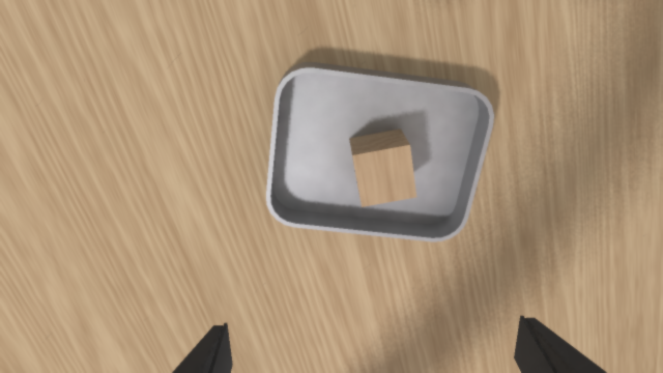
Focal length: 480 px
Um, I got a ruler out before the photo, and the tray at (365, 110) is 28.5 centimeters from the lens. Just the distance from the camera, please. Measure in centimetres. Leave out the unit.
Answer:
28.5
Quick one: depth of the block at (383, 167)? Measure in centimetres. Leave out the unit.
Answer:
26.5
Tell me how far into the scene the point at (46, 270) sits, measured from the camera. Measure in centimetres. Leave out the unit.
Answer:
32.5
